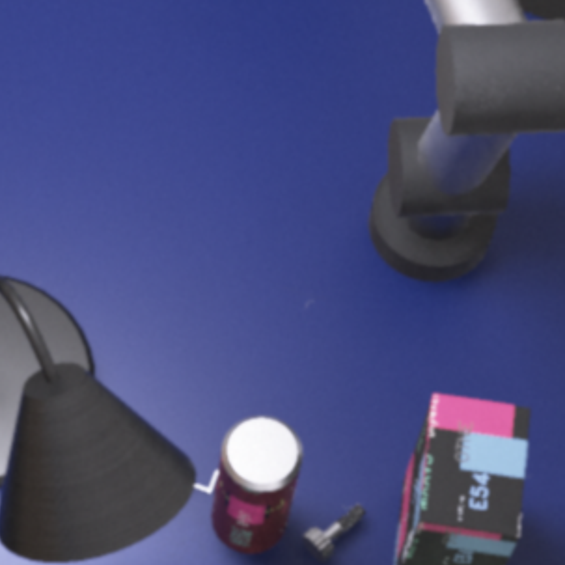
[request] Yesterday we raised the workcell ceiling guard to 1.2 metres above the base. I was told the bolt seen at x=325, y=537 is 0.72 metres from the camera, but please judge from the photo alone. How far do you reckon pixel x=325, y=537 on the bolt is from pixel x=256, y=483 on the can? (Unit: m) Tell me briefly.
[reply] Just about 0.12 metres.
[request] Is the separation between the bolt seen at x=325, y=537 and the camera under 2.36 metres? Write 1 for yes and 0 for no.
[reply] 1
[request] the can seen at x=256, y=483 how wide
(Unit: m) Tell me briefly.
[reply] Around 0.05 metres across.
